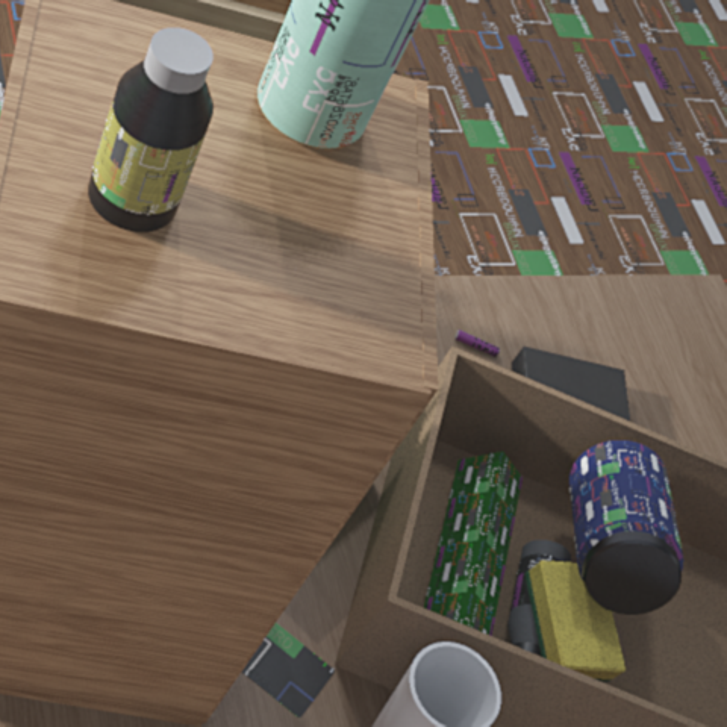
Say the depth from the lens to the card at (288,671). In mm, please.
1143 millimetres
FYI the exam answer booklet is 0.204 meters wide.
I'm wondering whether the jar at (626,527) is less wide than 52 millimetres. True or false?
False
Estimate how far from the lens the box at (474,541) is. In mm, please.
1200 millimetres
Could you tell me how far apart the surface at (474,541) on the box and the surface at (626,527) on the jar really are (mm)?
132 millimetres
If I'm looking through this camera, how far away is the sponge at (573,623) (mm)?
1160 millimetres
